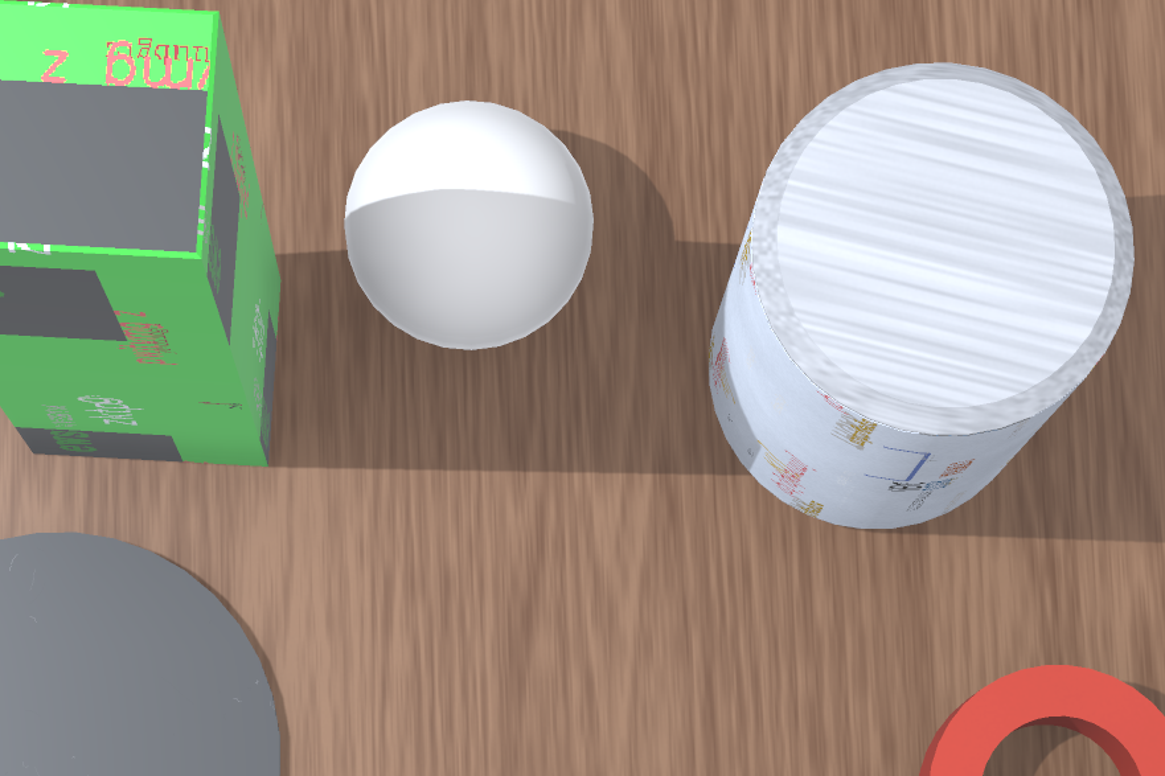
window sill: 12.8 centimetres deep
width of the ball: 4.9 centimetres
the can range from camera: 62.9 centimetres
